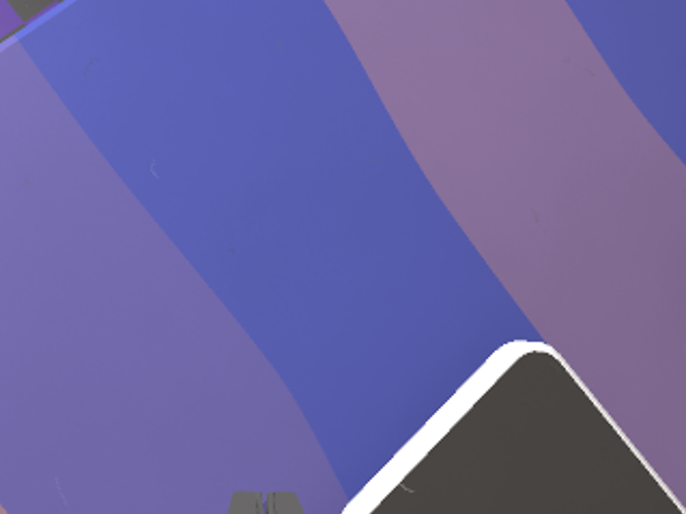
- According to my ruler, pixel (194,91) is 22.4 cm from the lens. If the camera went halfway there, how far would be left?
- 11.2 cm
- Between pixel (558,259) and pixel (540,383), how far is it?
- 4.1 cm
